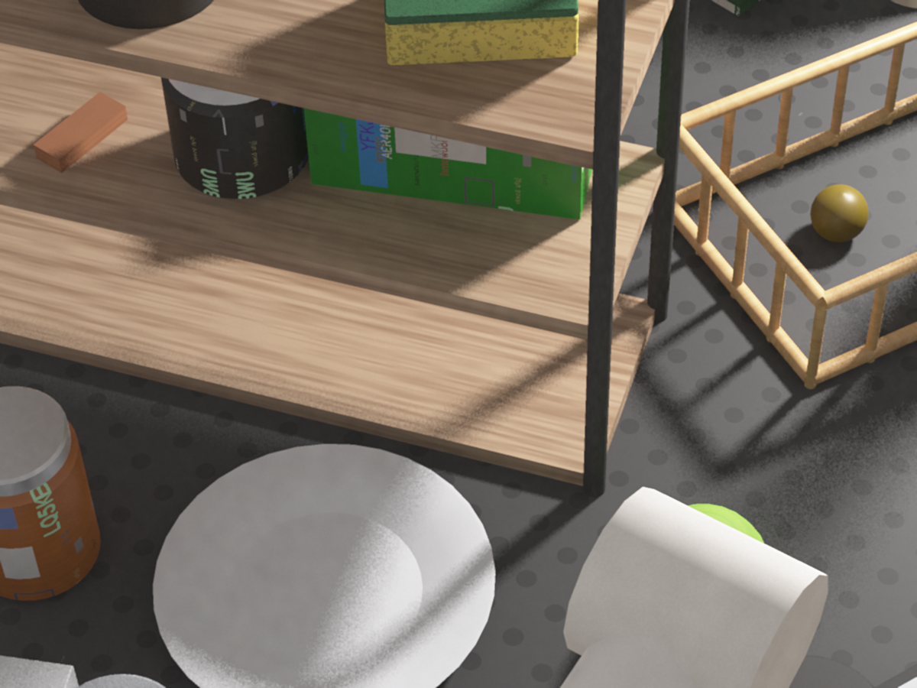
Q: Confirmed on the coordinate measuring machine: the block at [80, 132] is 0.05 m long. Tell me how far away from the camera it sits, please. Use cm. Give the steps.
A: Actual size = 5.0 cm (from the question)
Edges: (43, 162), (118, 101)
Apparent size = sqrt((118 - 43)**2 + (162 - 101)**2) = 97 px
Focal length ~ 2310 px
Depth = focal length * actual size / apparent size = 2310 * 5.0 / 97 = 119.1 cm
